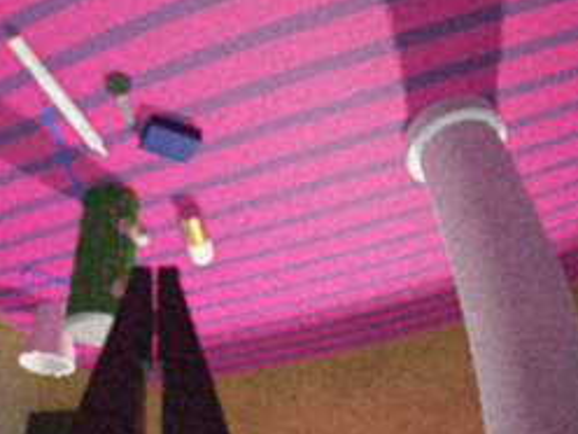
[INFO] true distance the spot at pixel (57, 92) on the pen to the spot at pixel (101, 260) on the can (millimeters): 131
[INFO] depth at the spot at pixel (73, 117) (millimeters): 353
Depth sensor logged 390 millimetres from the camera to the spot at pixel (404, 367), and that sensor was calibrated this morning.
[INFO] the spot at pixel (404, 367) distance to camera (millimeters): 390
